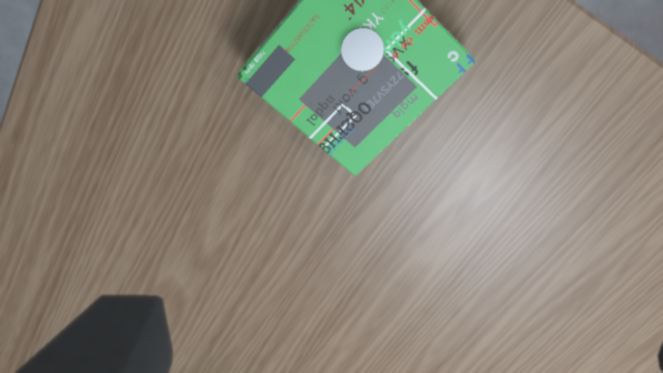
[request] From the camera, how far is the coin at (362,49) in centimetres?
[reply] 22.5 cm from the camera.
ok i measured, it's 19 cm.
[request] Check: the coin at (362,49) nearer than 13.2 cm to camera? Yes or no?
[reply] No
